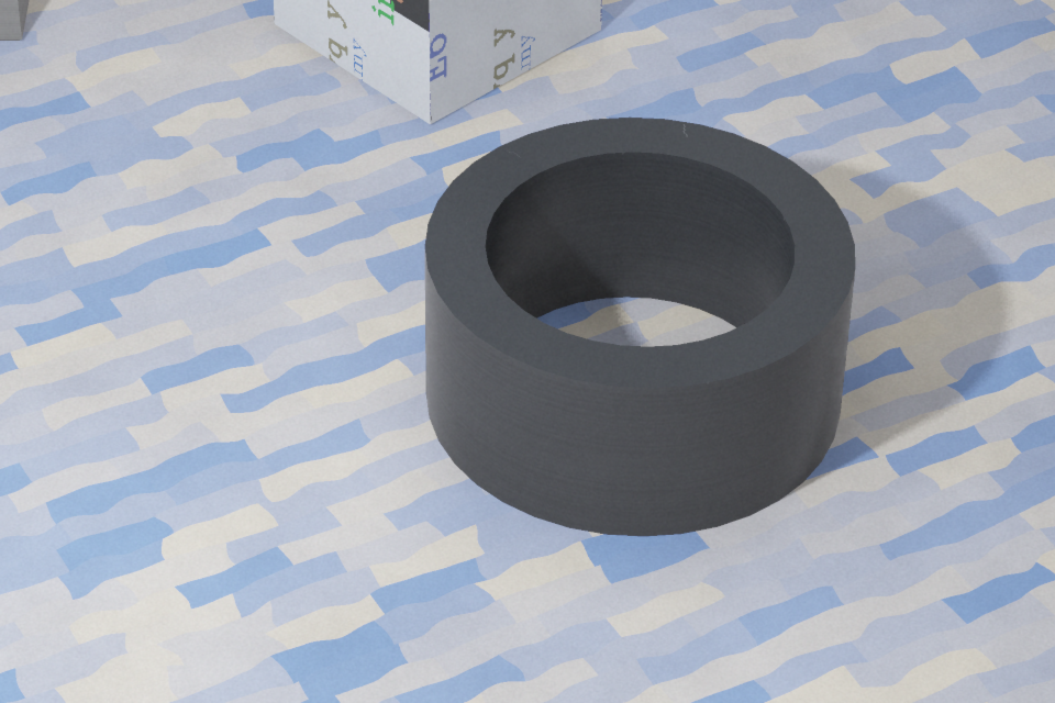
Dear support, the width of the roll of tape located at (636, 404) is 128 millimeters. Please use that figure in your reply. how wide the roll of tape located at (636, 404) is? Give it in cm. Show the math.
Actual size = 12.8 cm, as given
There's nothing to calculate: the width is 12.8 cm.
